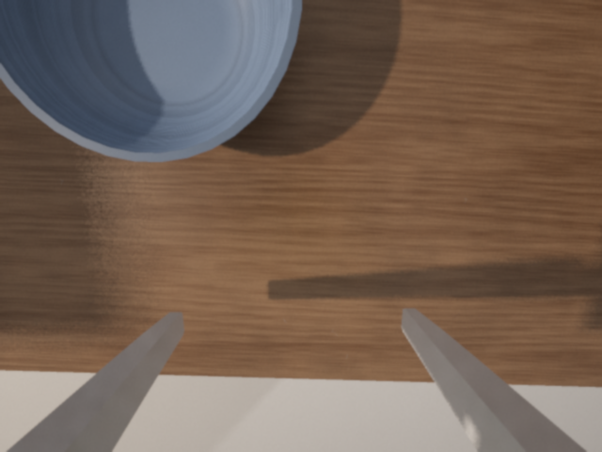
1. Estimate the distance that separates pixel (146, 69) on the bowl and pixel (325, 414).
about 1381 mm
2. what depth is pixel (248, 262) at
about 131 mm
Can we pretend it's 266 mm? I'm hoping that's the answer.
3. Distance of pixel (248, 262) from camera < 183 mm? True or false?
true
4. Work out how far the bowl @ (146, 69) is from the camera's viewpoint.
about 108 mm
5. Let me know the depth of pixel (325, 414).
about 1164 mm
